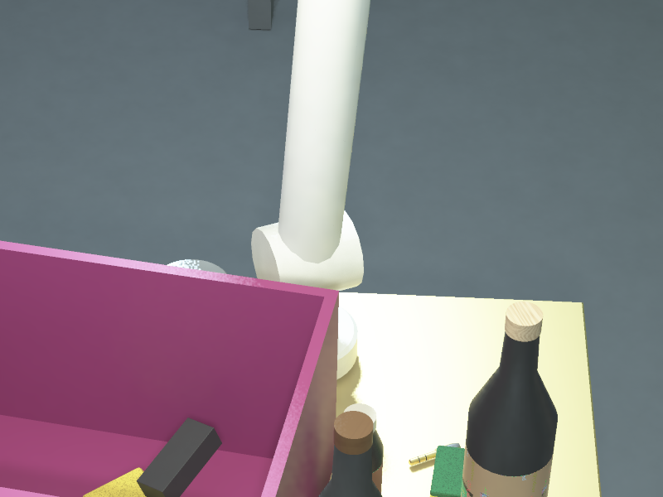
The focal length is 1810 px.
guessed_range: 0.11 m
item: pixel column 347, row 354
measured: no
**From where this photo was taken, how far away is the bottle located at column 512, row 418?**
Around 1.51 m.

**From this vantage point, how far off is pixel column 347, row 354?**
Approximately 1.83 m.

